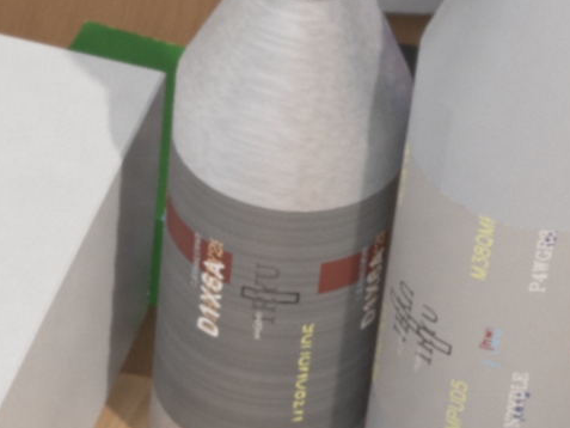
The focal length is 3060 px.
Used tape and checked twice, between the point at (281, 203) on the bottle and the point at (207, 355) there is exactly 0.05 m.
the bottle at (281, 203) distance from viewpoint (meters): 0.64
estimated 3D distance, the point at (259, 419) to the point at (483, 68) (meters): 0.12
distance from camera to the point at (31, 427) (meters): 0.64
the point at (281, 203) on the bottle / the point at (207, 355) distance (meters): 0.05
